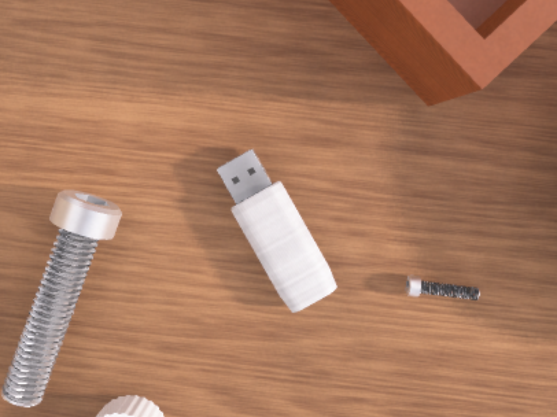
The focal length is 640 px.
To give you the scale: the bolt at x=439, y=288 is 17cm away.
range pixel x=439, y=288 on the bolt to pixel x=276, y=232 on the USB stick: 5cm.
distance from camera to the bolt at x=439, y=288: 17cm.
